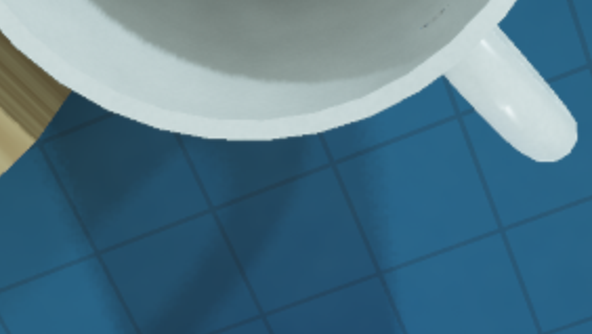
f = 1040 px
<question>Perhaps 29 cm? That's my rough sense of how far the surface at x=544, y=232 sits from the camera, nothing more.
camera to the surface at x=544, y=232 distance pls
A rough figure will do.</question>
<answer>26 cm</answer>
